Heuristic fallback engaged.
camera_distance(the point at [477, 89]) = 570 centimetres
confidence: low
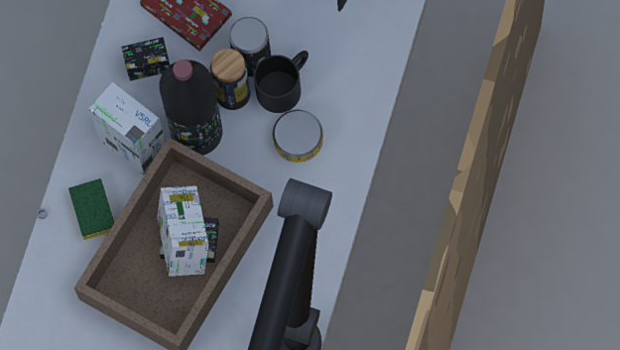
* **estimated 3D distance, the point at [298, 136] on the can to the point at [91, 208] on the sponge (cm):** 37
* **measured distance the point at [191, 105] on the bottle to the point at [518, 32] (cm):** 64
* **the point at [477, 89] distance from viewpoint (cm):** 520
